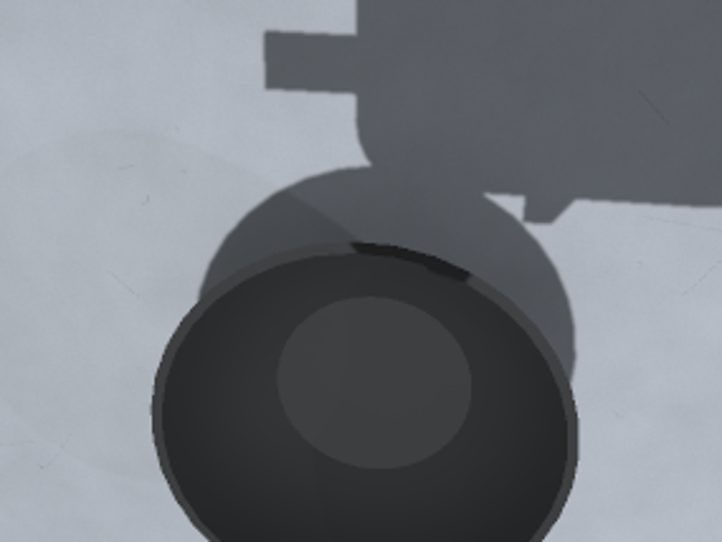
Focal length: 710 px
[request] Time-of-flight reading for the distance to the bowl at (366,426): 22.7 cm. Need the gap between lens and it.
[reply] 22.7 cm.
